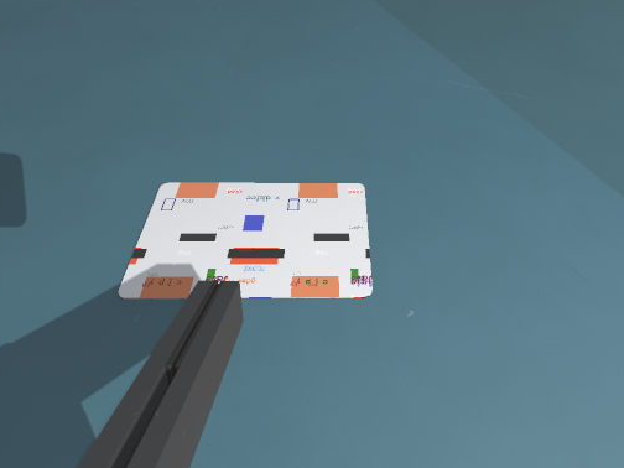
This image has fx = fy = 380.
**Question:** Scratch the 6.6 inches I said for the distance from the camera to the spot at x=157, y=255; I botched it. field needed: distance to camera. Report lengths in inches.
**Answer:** 5.6 inches

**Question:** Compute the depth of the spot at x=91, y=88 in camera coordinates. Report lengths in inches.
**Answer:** 8.4 inches

